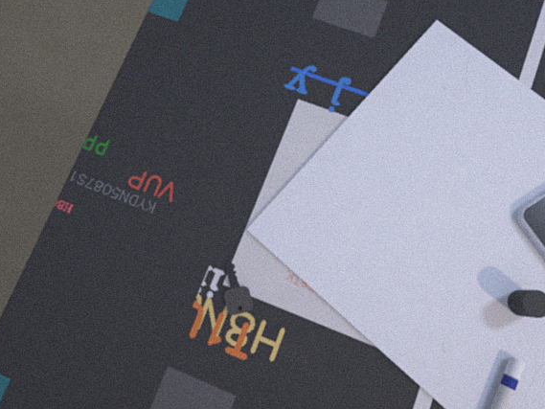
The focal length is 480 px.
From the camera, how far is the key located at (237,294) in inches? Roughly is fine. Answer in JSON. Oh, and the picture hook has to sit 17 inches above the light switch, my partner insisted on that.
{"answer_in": 16}
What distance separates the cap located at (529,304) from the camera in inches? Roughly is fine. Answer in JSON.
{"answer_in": 14}
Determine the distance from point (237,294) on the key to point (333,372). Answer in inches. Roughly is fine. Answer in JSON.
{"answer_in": 4}
